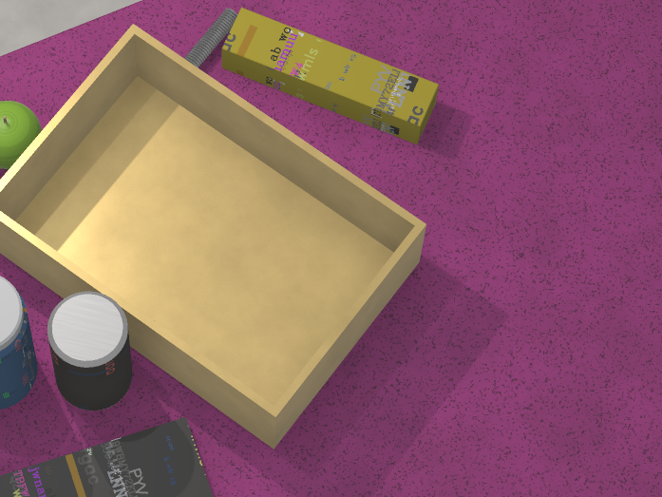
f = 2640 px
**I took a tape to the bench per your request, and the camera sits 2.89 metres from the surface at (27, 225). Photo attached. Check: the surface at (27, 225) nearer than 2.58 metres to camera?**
no

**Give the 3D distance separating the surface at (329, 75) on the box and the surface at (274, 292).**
It comes to 0.25 metres.

